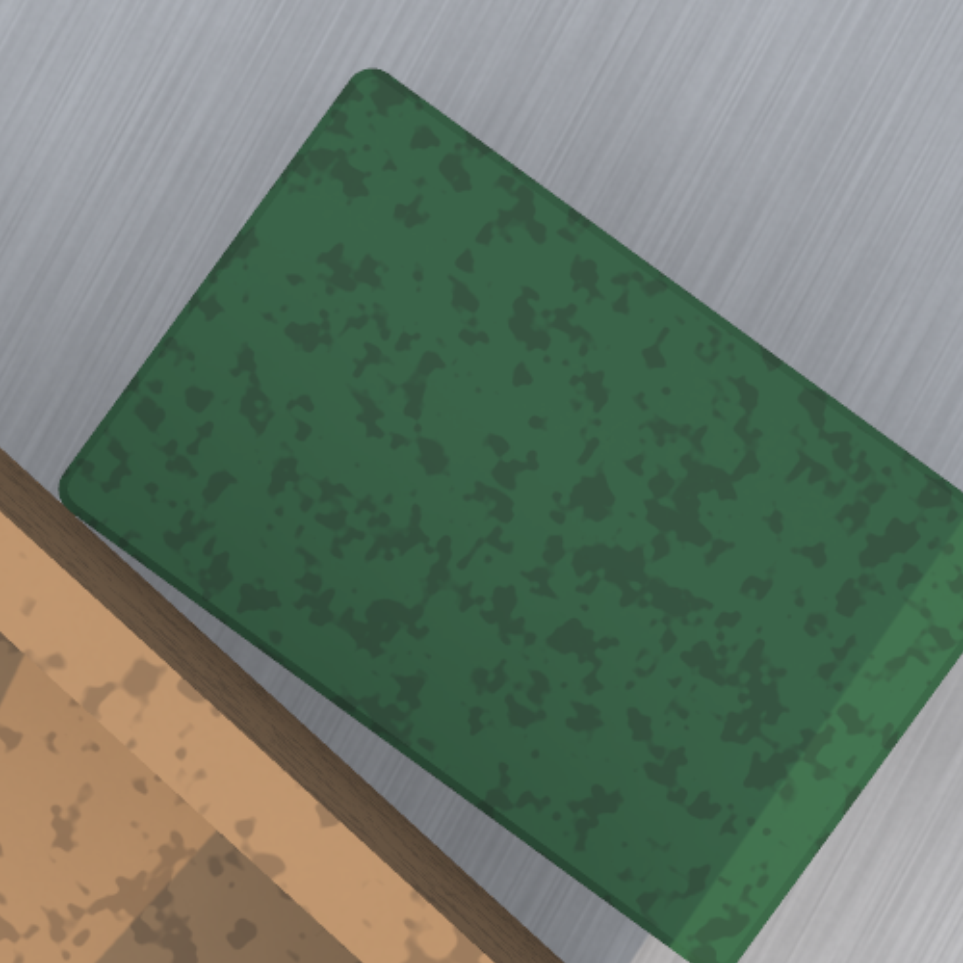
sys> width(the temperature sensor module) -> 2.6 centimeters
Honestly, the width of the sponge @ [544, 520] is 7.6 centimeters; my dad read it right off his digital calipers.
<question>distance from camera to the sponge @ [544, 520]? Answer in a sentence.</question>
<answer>The depth is 92.3 centimeters.</answer>
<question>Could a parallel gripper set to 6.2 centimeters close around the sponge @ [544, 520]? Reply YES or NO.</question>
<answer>NO.</answer>
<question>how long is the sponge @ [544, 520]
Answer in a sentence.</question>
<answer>It's 11.7 centimeters long.</answer>
